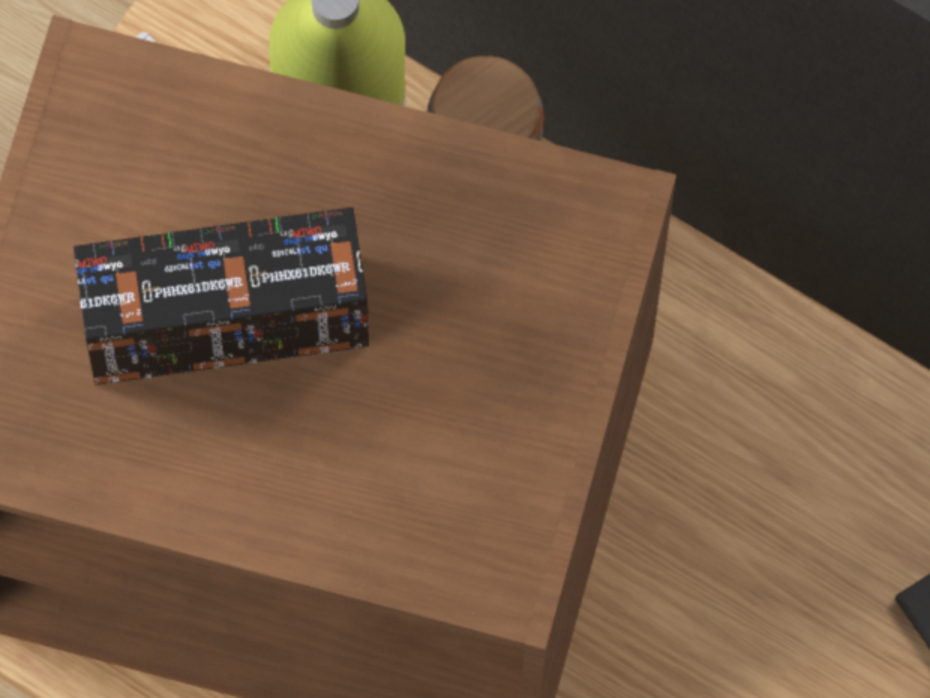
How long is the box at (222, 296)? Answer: Roughly 17 centimeters
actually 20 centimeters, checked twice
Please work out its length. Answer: 20 centimeters
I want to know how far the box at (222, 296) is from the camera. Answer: Roughly 364 centimeters
